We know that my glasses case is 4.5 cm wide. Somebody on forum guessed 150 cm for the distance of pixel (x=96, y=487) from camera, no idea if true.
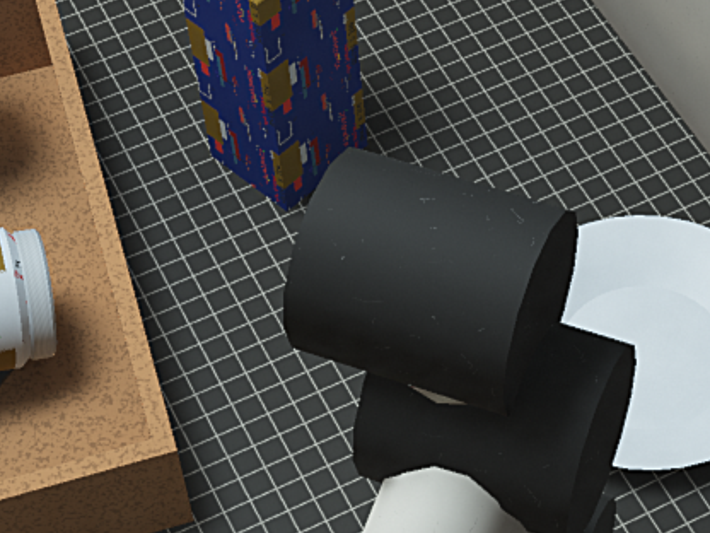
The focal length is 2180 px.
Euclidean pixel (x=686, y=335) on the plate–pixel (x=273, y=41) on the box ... 30.3 cm
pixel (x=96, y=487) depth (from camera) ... 120.4 cm
